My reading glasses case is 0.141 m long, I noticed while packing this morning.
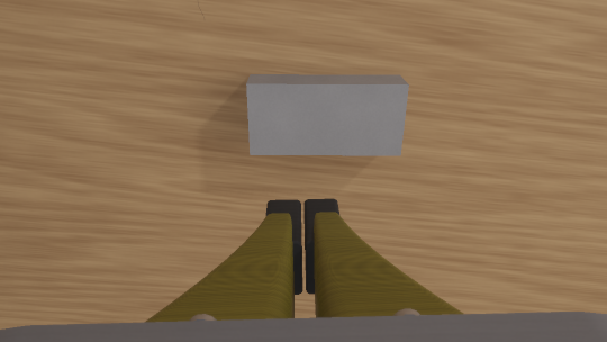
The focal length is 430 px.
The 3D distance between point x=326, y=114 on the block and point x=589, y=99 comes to 0.118 m.
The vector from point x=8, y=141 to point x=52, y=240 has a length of 0.053 m.
